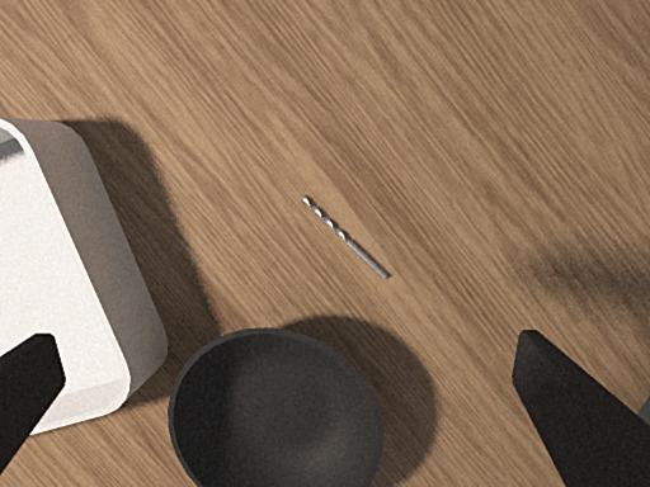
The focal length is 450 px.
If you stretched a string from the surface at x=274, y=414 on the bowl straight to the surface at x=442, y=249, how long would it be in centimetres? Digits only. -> 12.9
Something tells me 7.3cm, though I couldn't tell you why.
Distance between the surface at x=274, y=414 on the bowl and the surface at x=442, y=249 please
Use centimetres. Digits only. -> 12.9
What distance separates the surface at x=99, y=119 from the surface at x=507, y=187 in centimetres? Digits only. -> 20.7
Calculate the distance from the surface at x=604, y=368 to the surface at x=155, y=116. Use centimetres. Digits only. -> 26
